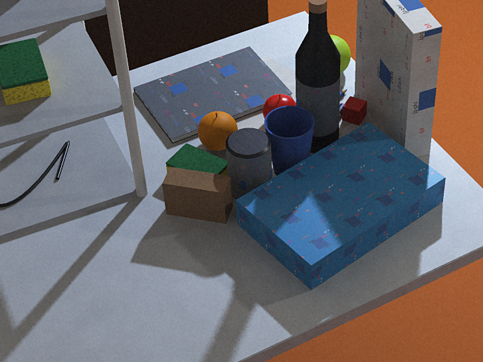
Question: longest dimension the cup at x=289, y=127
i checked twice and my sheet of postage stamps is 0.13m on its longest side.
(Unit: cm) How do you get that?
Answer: Distance from the camera ≈ 178.3 cm
Opposite edges: (286, 105), (297, 163)
Apparent size = √((297 − 286)² + (163 − 105)²) = 59 px
Focal length ≈ 1060 px
True size = distance from the camera × apparent size ÷ focal length = 178.3 × 59 ÷ 1060 = 9.9 cm
